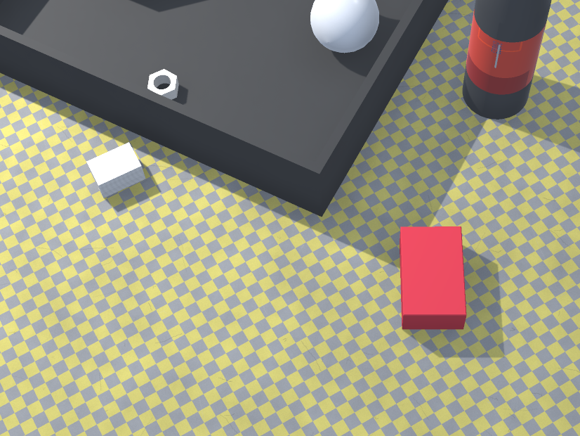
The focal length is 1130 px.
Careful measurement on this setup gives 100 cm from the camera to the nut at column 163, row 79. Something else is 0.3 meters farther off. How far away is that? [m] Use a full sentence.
That comes to 1.3 meters.
